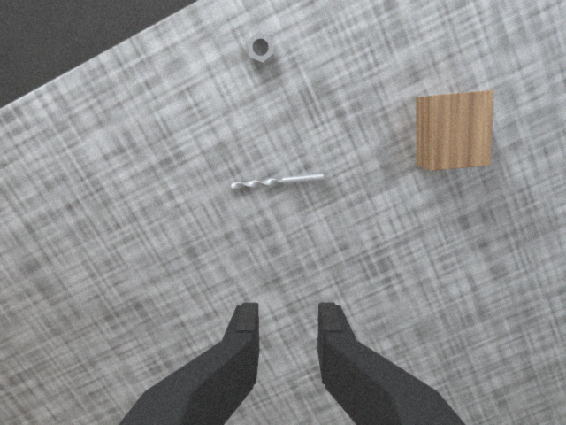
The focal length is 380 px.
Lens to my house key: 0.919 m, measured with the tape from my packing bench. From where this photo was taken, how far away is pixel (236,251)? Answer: 0.339 m
